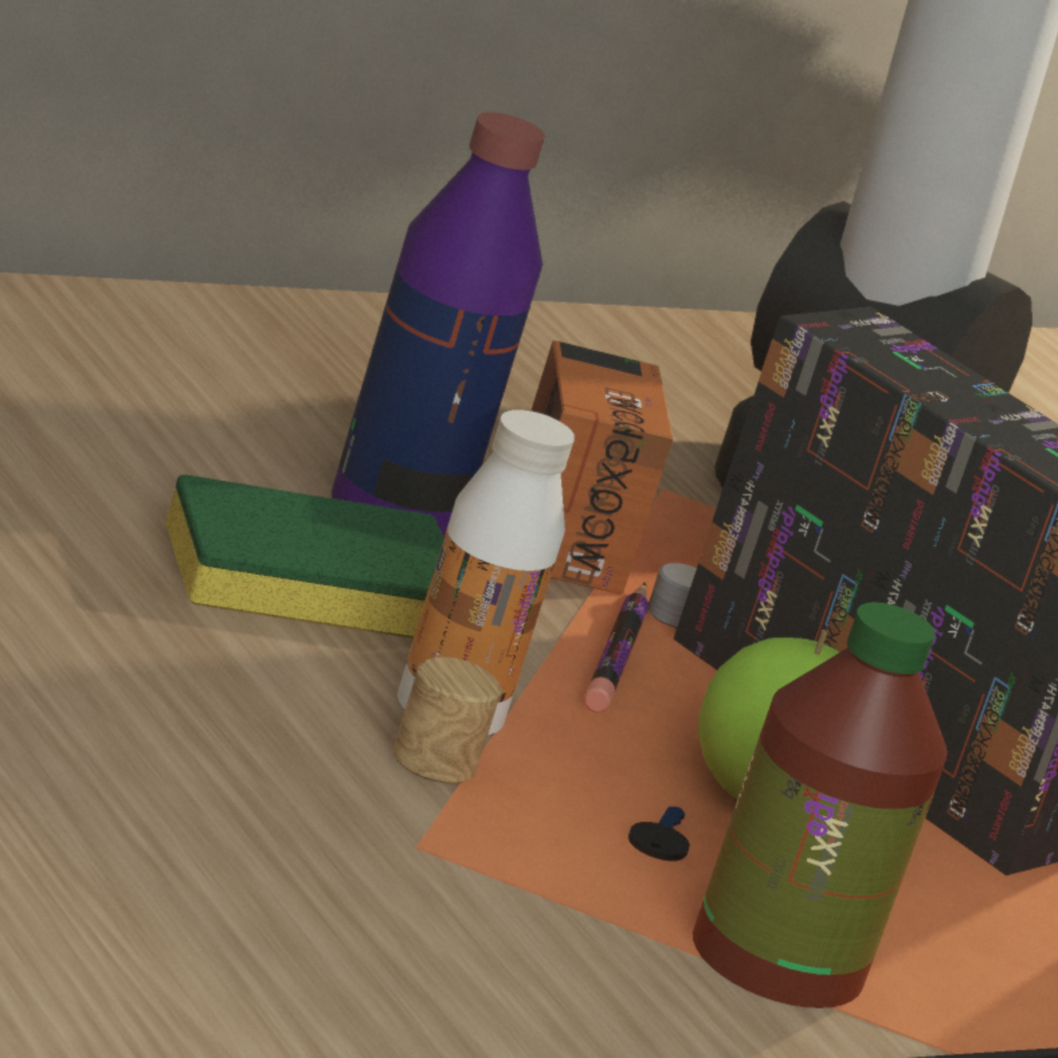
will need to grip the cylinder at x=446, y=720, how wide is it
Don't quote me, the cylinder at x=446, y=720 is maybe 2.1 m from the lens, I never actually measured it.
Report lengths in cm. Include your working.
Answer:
Depth ≈ 170.9 cm
Opposite edges: (405, 707), (487, 732)
Apparent size = √((487 - 405)² + (732 - 707)²) = 86 px
Focal length ≈ 4400 px
True size = depth · apparent size / focal length = 170.9 · 86 / 4400 = 3.3 cm
